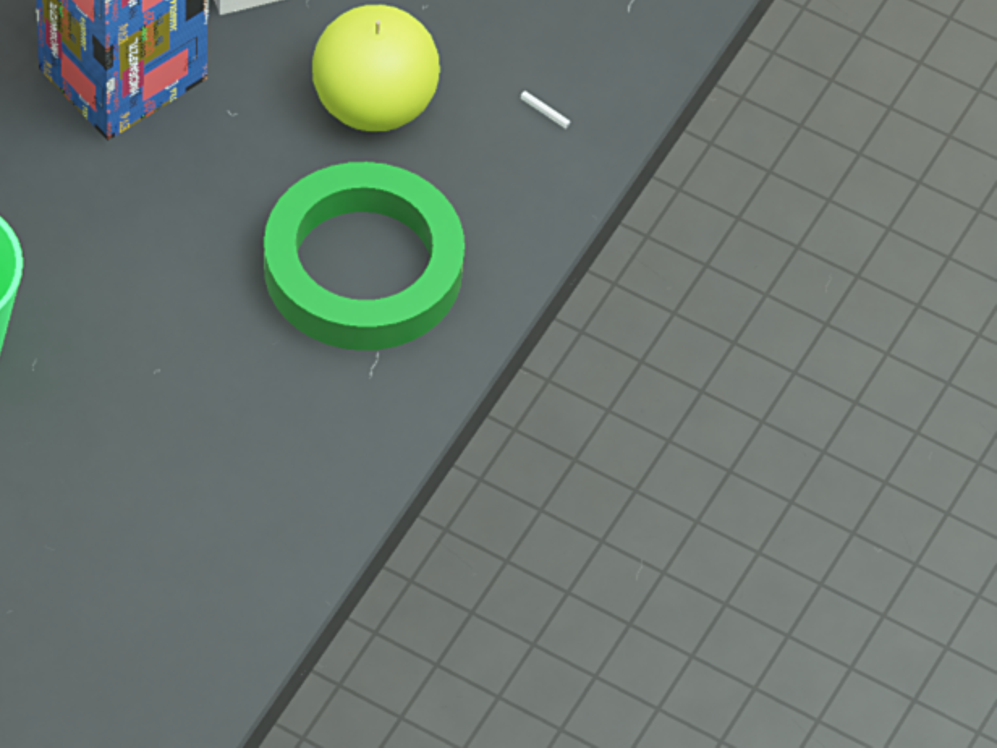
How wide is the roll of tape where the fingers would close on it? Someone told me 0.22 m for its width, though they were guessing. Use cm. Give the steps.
Distance from the camera: about 296.6 cm
Endpoints: (264, 256), (462, 256)
Size in pixels = 462 - 264 = 198 px
Focal length: about 5400 px
True size = distance from the camera * size in pixels / focal length = 296.6 * 198 / 5400 = 10.9 cm
